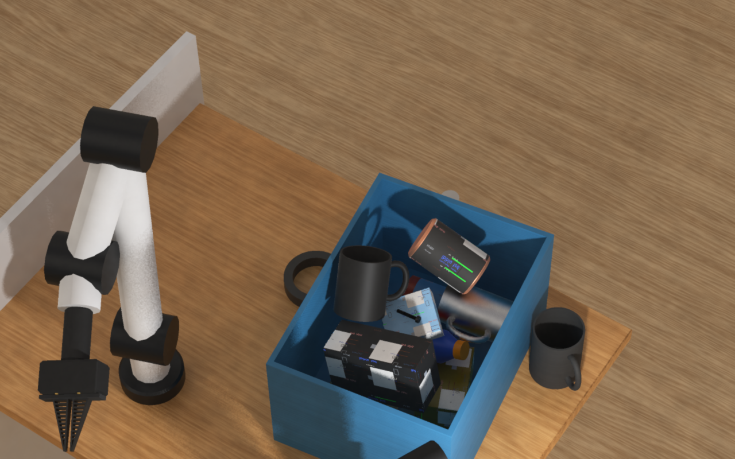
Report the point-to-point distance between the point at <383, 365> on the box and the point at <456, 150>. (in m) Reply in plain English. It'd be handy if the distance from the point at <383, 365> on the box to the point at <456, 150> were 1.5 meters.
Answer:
1.7 meters or so.
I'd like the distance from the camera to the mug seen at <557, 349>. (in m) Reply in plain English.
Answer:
Approximately 2.9 meters.
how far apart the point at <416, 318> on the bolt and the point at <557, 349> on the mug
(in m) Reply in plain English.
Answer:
About 0.2 meters apart.
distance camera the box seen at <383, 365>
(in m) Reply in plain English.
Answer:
The camera is 2.8 meters from the box seen at <383, 365>.
